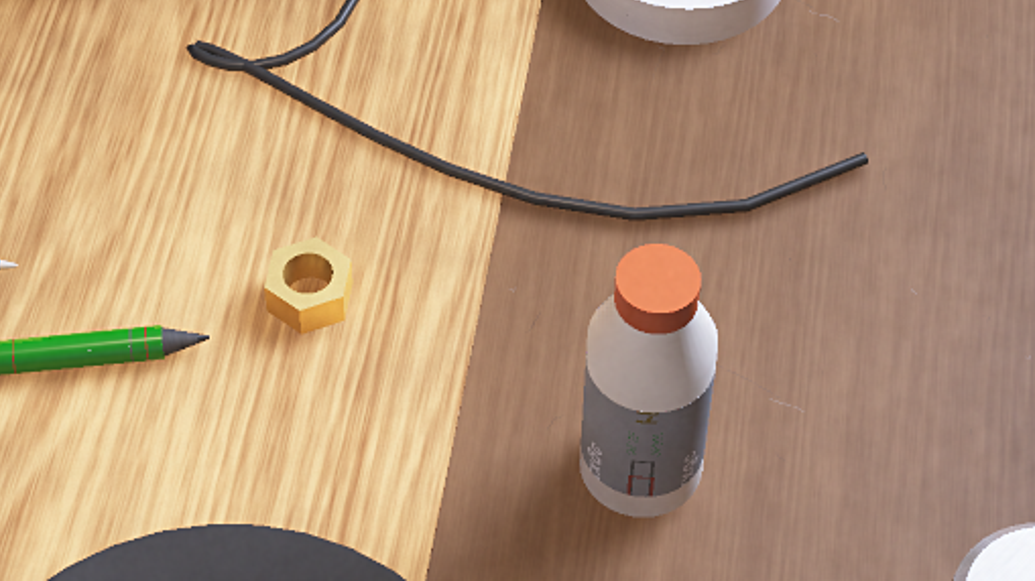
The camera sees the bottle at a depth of 90.9 cm.
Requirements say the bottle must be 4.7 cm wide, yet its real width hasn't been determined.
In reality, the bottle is 4.6 cm wide.
